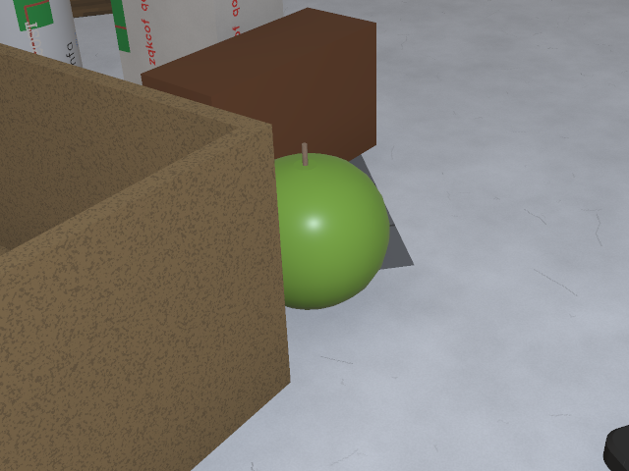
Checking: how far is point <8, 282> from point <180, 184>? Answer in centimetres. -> 6.4 cm
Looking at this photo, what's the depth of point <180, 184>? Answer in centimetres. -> 27 cm
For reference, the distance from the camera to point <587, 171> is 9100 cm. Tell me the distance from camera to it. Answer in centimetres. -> 9100 cm can't be right. It looks like about 50.9 cm.
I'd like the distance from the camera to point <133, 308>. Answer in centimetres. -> 26.9 cm
